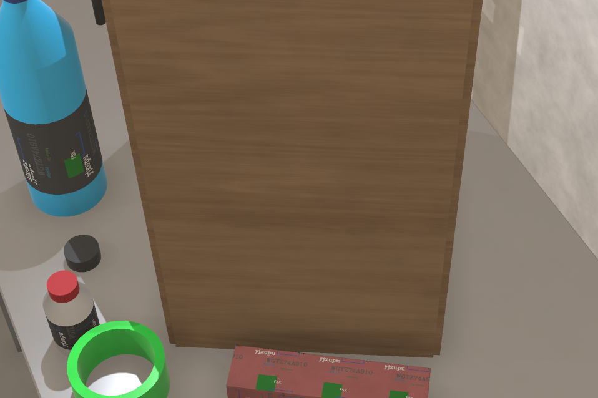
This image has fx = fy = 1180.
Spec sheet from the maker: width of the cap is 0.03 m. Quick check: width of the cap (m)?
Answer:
0.03 m.
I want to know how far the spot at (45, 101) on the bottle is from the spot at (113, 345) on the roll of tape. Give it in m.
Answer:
0.21 m.
